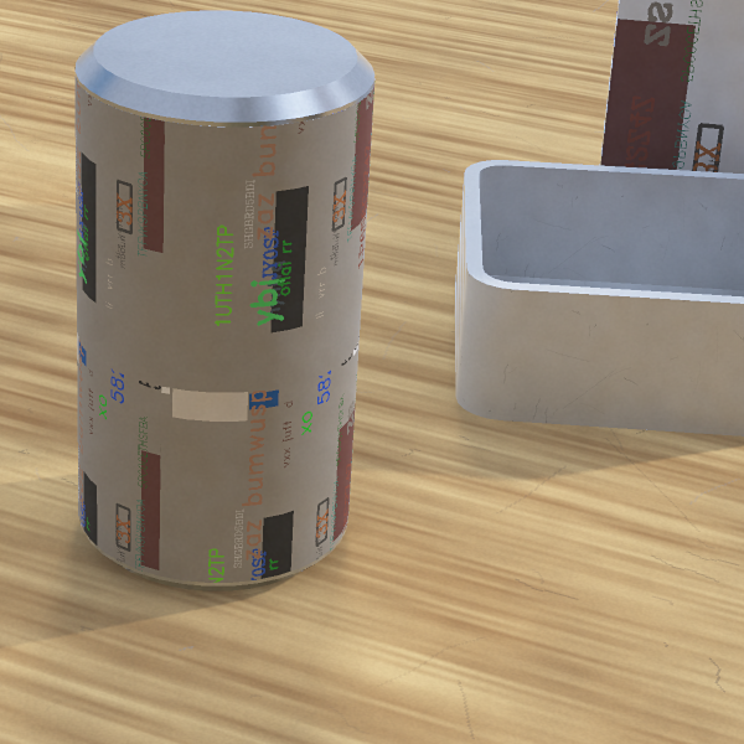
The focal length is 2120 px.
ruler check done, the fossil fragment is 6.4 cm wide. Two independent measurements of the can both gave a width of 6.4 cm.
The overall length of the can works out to 13.3 cm.
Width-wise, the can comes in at 6.4 cm.
